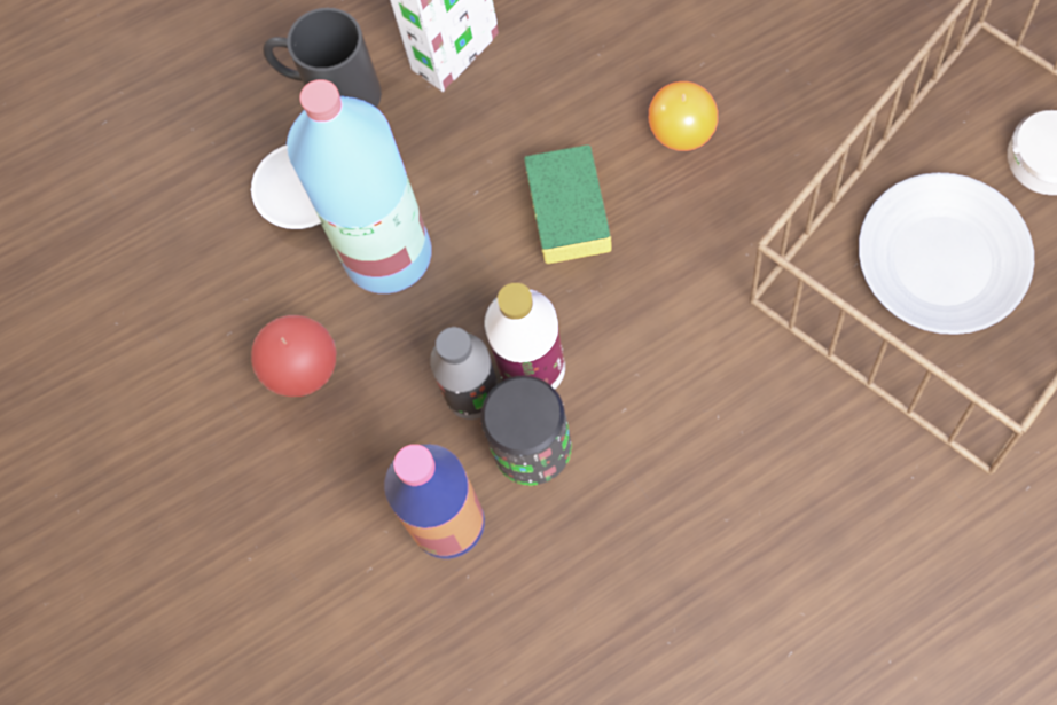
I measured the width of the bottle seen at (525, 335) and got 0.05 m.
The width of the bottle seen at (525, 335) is 0.05 m.
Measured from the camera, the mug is 1.27 m away.
